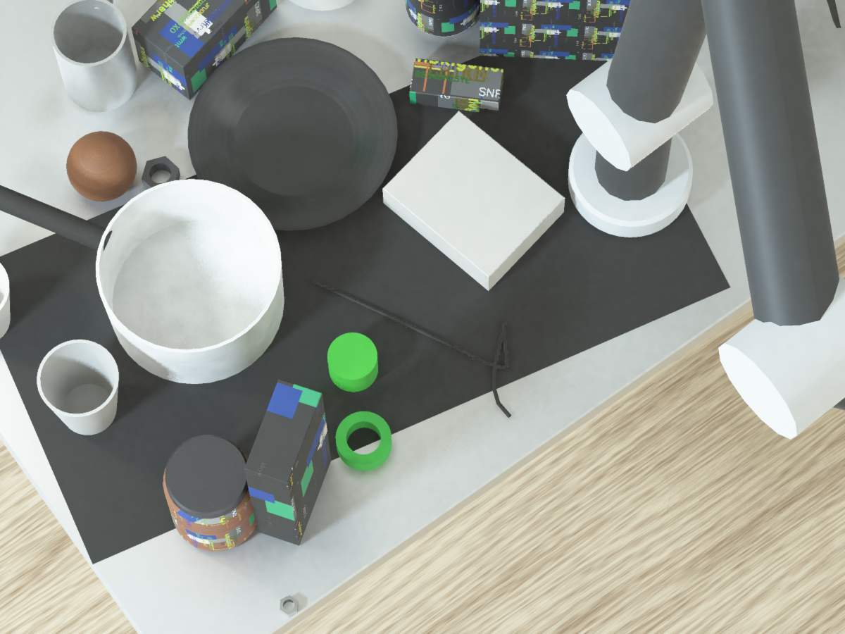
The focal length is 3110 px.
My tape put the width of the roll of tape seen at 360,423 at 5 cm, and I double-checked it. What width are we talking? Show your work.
Physical size ≈ 5.0 cm, as given
There's nothing to calculate: the width is 5.0 cm.
